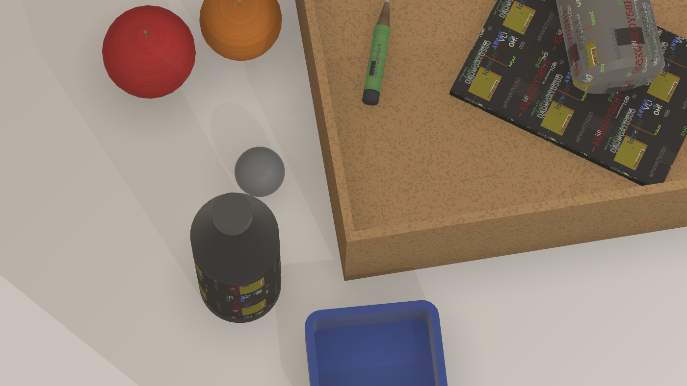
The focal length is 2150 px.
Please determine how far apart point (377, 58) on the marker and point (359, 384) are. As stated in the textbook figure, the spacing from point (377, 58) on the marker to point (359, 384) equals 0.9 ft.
0.9 ft
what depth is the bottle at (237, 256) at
The camera is 5.2 ft from the bottle at (237, 256).
